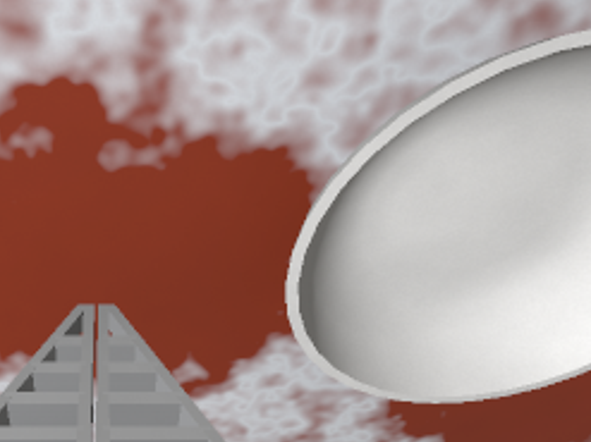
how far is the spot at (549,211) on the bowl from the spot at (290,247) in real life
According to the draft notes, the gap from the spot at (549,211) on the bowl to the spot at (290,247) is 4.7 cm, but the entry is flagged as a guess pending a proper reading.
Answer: Approximately 6.8 cm.
